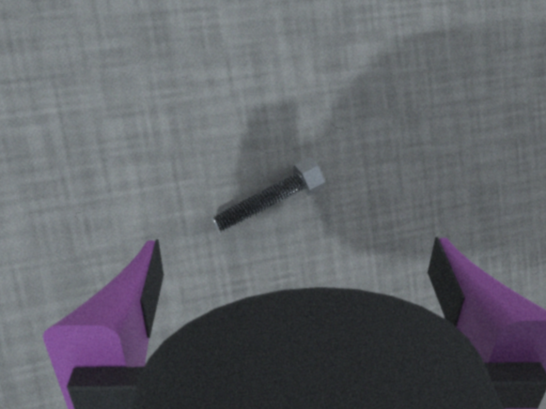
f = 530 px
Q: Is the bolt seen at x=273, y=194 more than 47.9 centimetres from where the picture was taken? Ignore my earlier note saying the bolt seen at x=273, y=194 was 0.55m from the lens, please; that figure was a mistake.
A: No
